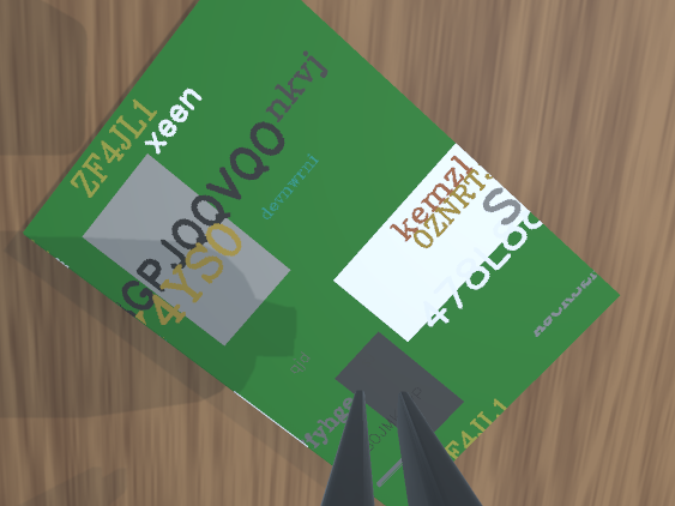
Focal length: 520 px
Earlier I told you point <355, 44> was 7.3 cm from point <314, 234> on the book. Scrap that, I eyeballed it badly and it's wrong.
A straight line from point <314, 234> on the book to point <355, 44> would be 7.4 cm long.
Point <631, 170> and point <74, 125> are 22.2 cm apart.
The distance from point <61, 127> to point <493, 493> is 24.4 cm.
